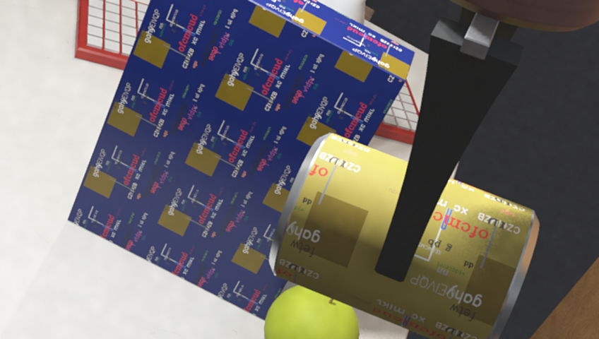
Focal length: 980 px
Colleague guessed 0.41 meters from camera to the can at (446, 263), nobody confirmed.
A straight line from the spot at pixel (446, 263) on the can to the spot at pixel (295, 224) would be 0.069 meters long.
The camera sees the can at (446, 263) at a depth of 0.426 meters.
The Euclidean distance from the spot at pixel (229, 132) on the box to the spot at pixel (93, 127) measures 0.248 meters.
